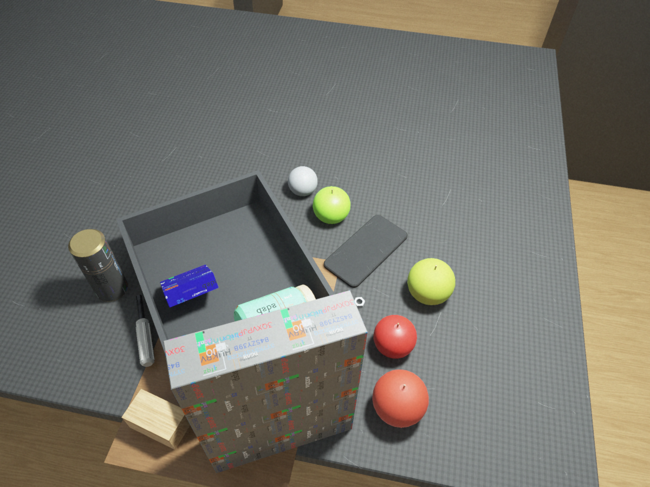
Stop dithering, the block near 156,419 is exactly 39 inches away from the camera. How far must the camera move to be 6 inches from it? 33 inches.
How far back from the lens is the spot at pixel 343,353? 29.8 inches.
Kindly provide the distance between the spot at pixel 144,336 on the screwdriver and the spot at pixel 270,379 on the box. 18.9 inches.
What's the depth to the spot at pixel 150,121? 61.9 inches.
